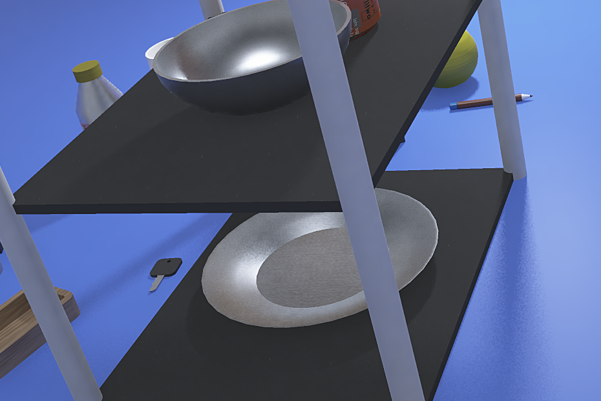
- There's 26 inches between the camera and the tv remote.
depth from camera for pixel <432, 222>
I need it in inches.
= 32.9
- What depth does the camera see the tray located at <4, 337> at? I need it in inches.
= 35.1
